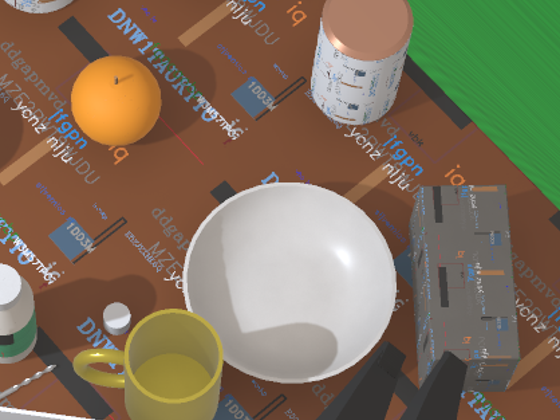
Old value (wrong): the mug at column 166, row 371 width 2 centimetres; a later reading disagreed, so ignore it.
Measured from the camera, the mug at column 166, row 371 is 175 centimetres away.
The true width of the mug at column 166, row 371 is 9 centimetres.
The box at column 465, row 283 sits 170 centimetres from the camera.
